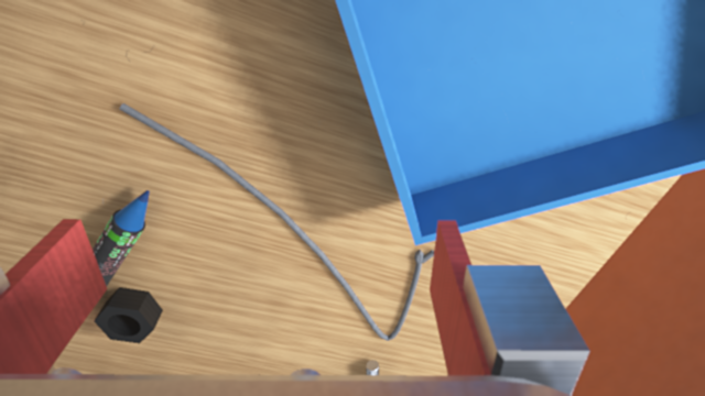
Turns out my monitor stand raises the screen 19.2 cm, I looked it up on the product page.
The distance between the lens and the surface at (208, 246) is 26.4 cm.
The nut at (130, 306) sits 26.9 cm from the camera.
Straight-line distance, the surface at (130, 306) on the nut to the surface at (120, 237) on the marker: 5.8 cm.
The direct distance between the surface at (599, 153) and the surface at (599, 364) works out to 173.2 cm.
